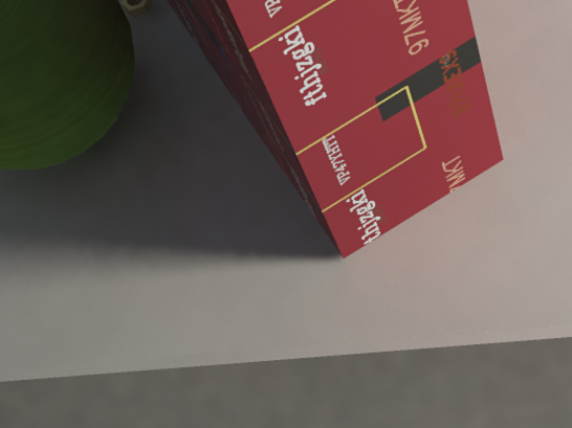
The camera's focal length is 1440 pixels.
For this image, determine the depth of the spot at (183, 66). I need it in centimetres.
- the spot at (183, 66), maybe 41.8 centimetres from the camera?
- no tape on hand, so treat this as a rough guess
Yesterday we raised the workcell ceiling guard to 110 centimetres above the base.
roughly 52.2 centimetres
